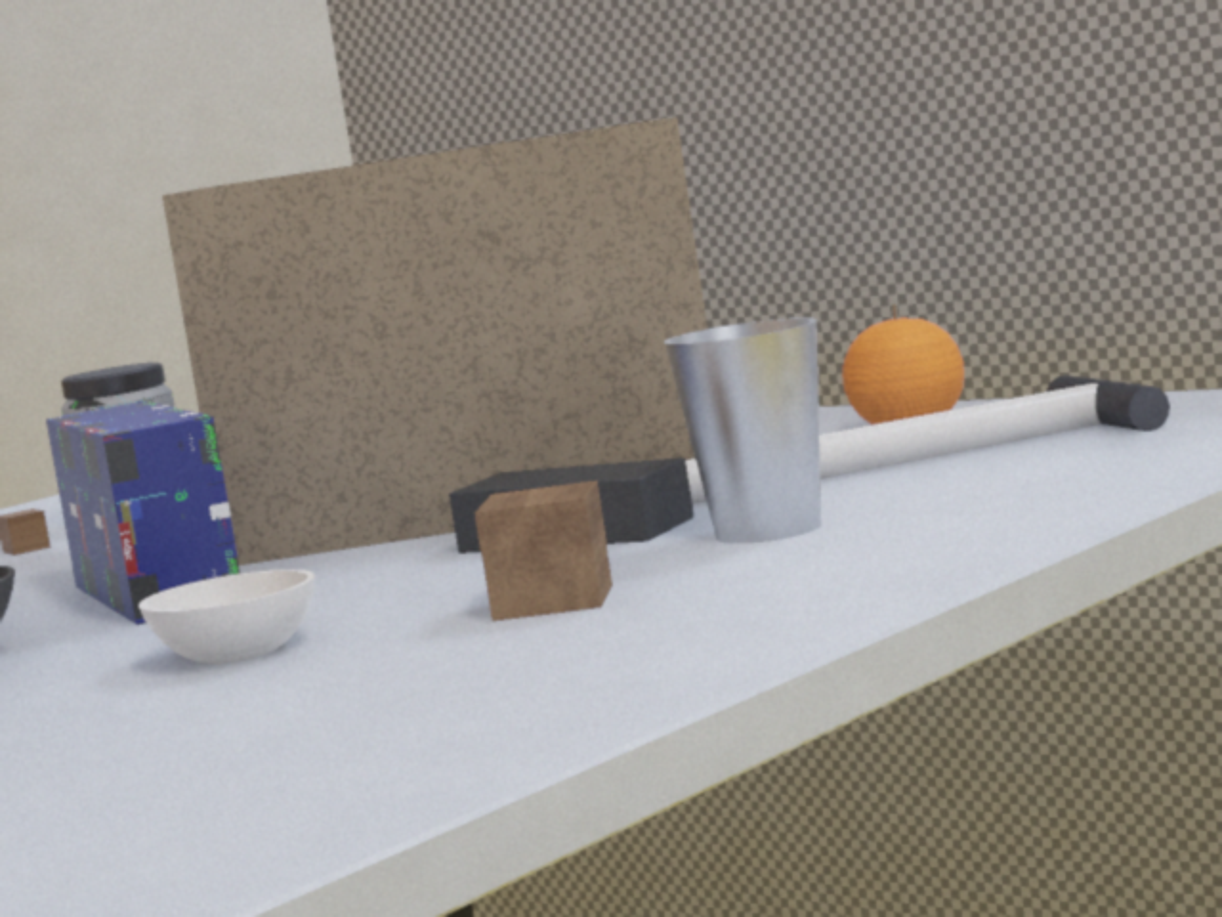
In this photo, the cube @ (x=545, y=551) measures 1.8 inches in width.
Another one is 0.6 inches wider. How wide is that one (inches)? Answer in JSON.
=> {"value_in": 2.4}
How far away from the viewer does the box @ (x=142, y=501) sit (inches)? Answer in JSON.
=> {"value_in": 38.6}
